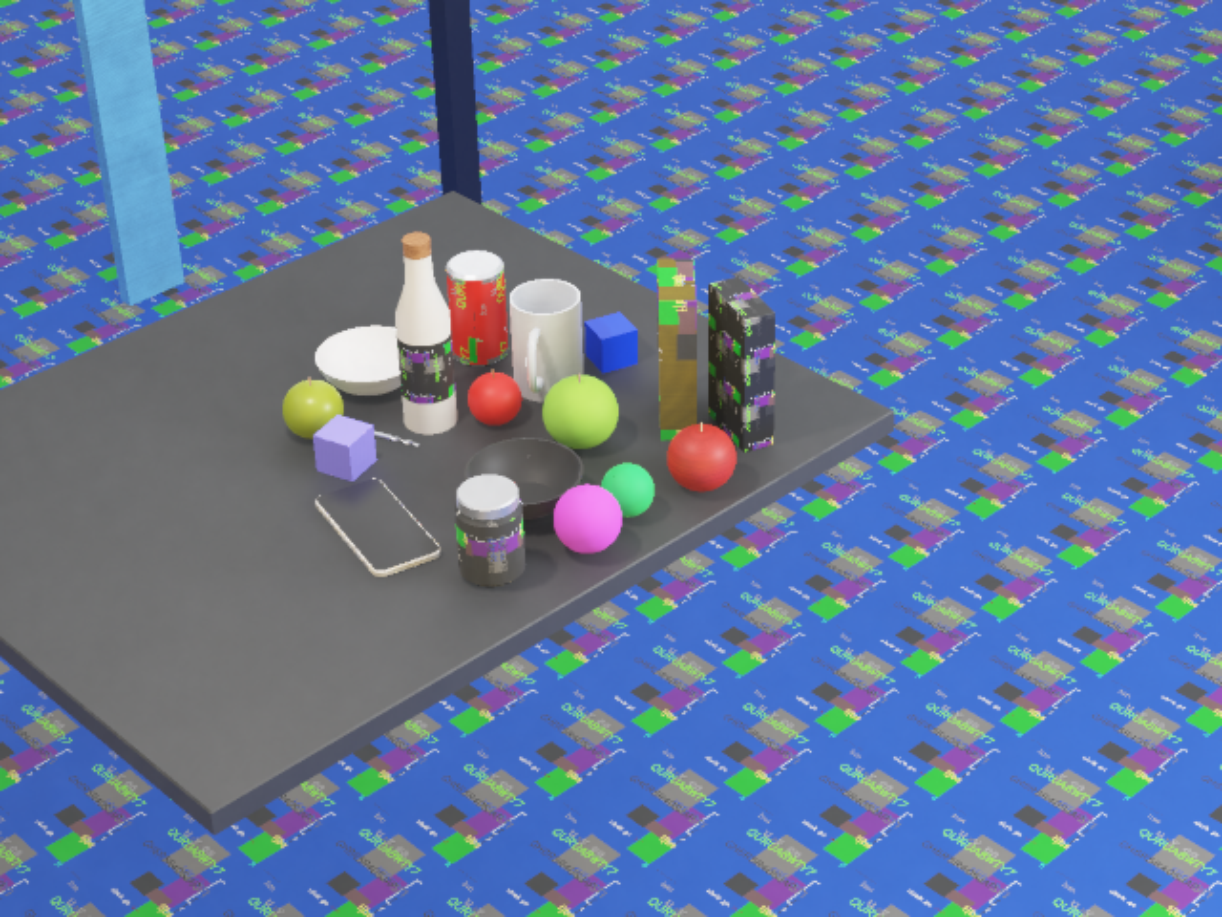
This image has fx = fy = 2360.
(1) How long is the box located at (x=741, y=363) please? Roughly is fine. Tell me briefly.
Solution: About 0.2 m.
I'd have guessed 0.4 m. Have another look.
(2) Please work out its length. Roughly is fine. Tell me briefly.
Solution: Around 0.2 m, longest side.
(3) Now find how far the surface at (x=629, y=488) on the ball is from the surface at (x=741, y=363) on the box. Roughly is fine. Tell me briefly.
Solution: Close to 0.2 m.
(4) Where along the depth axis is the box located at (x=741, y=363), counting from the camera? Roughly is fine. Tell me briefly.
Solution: Looks like 2.5 m.
